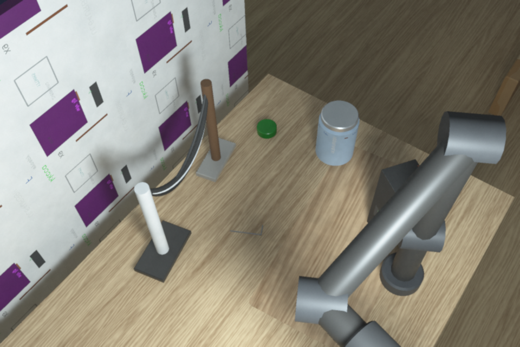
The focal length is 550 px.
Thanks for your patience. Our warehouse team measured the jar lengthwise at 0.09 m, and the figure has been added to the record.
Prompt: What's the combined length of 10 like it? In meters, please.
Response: 0.9 m

